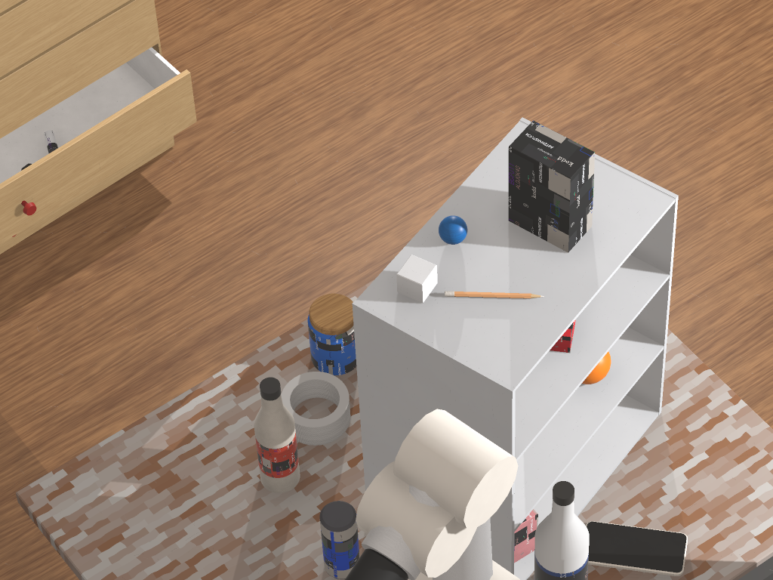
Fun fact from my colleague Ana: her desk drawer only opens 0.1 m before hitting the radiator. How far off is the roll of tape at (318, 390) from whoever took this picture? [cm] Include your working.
True span ≈ 9.1 cm
Edge pixels: (293, 416), (348, 395)
Span in the image = sqrt((348 - 293)^2 + (416 - 395)^2) = 59 px
Focal length ≈ 2680 px
Depth = focal length * true span / span in the image = 2680 * 9.1 / 59 = 413.4 cm
